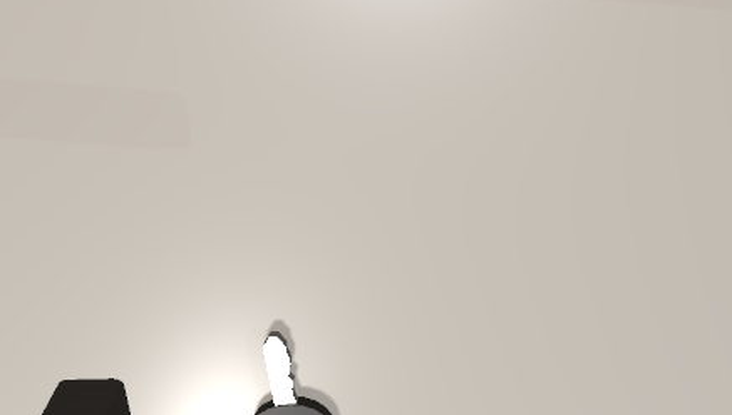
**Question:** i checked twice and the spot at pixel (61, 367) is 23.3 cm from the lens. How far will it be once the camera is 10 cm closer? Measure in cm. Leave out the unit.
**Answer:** 13.3

